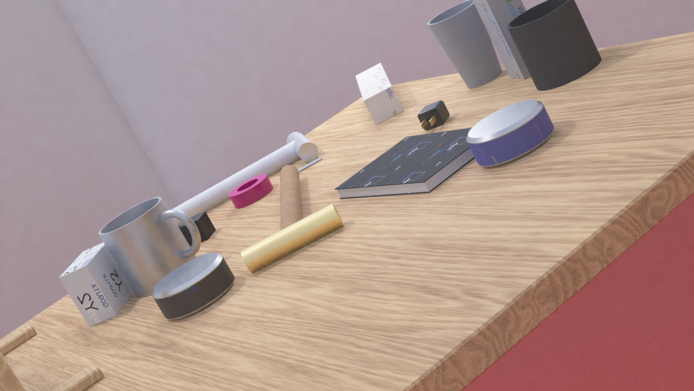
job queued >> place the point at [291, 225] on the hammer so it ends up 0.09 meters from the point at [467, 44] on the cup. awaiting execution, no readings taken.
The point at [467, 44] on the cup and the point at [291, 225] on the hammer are 0.39 meters apart.
